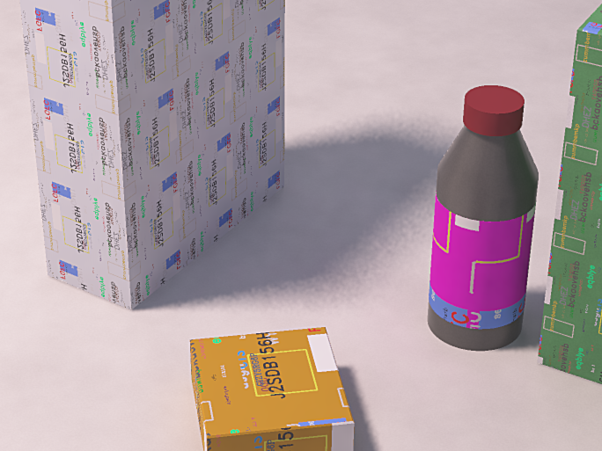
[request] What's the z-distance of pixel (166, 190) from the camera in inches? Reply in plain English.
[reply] 32.7 inches.
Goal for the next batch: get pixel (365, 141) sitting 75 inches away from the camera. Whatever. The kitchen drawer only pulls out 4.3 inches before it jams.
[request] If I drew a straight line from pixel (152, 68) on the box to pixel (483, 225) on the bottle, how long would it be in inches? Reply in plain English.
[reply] Approximately 7.5 inches.
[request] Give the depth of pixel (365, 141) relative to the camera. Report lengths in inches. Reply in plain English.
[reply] Somewhere near 39.2 inches.
